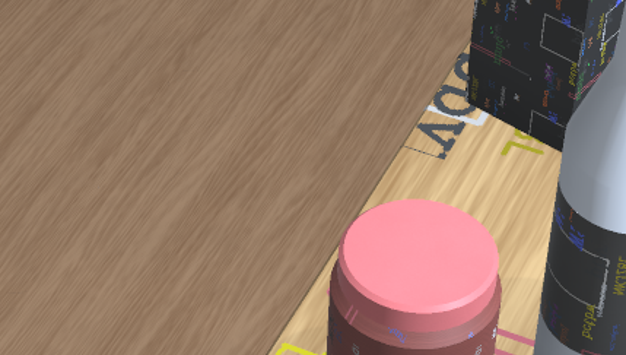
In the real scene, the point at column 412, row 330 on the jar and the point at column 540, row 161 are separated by 224 mm, point to point.
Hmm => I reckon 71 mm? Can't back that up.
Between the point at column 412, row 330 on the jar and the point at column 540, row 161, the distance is 224 mm.
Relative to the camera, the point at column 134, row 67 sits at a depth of 2329 mm.
